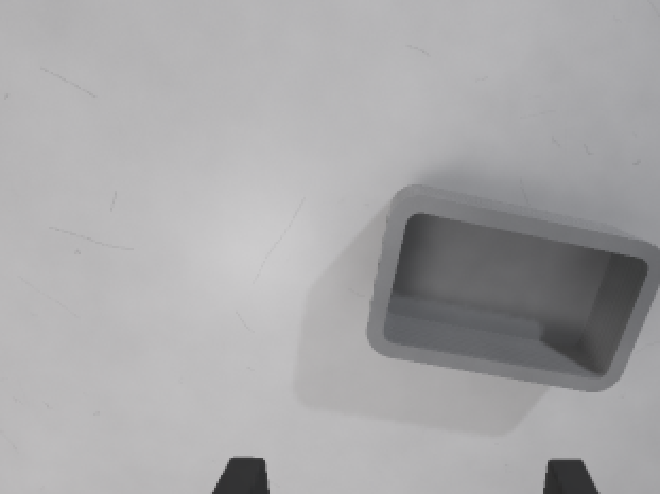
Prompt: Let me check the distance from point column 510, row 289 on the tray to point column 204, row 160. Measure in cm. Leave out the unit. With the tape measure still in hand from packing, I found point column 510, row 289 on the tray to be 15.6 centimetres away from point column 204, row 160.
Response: 15.6

